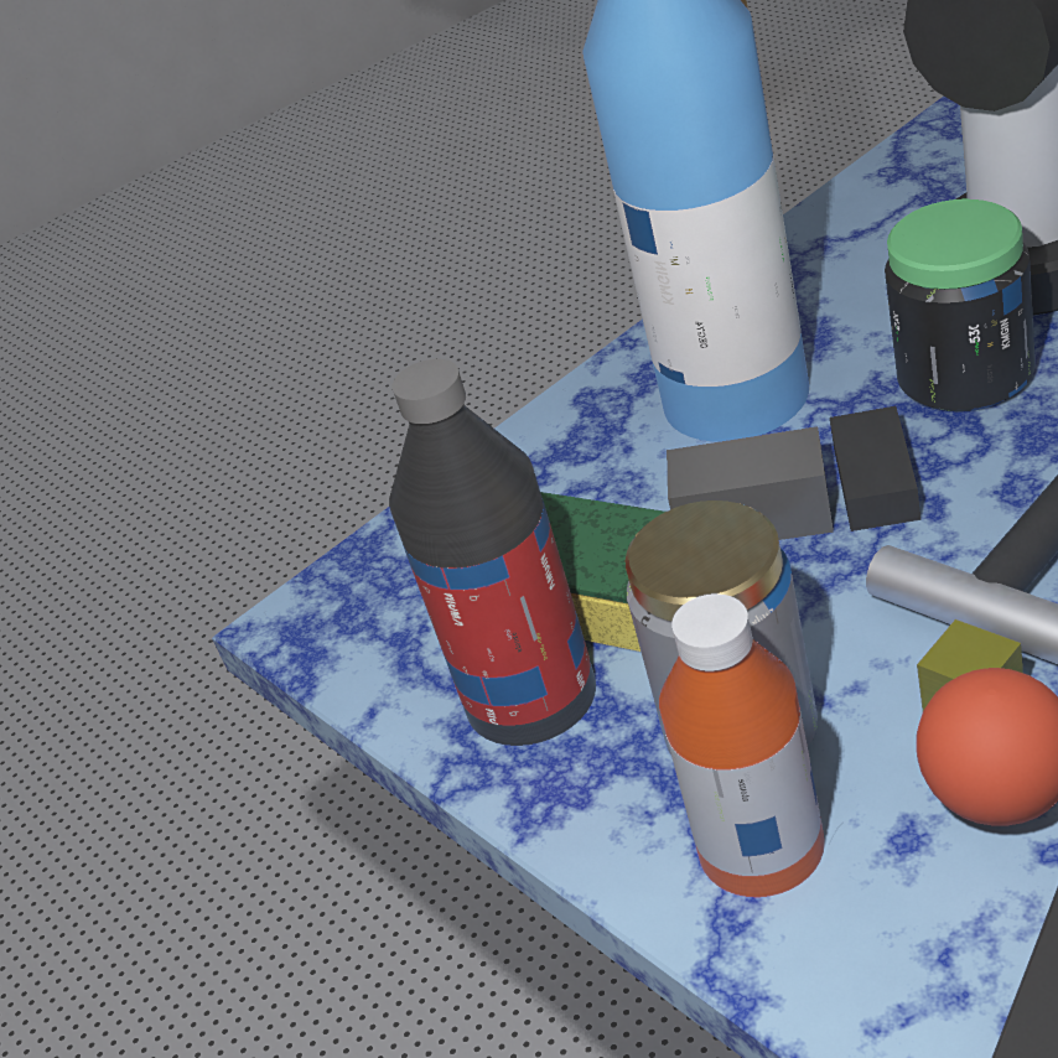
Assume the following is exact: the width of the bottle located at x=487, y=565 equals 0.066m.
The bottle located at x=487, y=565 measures 0.066m across.
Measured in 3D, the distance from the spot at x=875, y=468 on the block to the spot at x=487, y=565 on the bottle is 0.25m.
